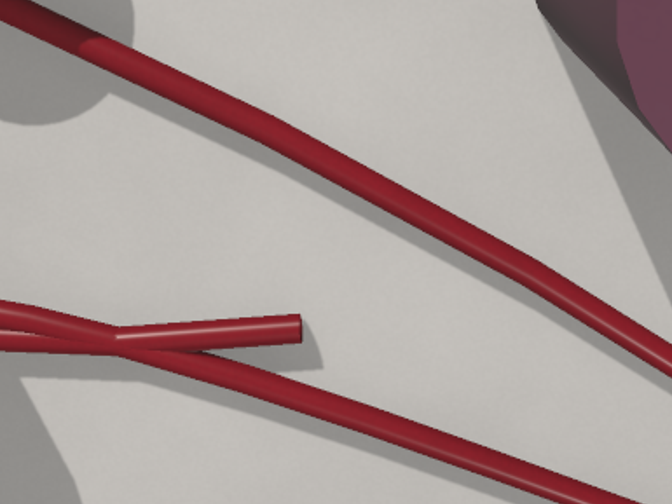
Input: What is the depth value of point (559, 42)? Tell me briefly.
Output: Depth: 18.2 centimeters.
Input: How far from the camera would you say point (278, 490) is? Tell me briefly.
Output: 20.8 centimeters or so.
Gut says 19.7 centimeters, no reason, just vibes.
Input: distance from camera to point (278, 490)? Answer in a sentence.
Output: I'd say 20.8 centimeters.
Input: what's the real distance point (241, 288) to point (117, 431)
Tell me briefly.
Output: Around 3.4 centimeters, point to point.
